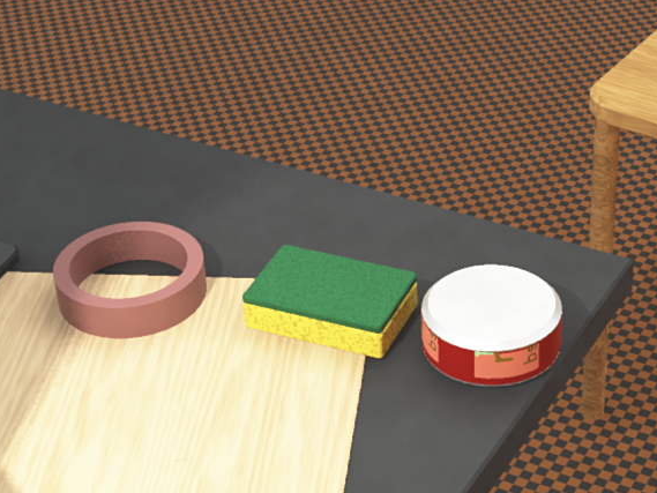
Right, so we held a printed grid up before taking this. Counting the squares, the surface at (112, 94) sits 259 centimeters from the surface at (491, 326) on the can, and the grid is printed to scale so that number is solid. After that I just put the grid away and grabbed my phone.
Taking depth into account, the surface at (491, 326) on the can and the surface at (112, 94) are 259 centimeters apart.
